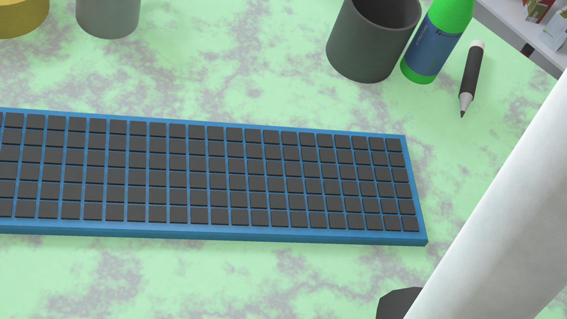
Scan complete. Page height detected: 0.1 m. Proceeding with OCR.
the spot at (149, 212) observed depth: 0.679 m
